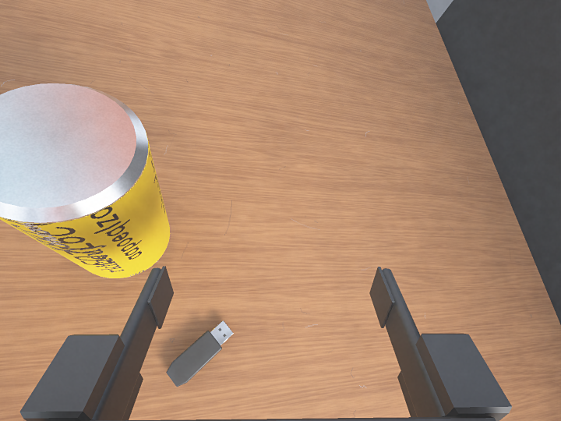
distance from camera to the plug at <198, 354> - 19cm
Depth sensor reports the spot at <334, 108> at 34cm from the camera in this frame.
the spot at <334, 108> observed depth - 34cm
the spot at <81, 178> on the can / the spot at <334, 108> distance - 29.4cm
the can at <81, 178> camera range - 10.8cm
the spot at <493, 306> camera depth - 28.8cm
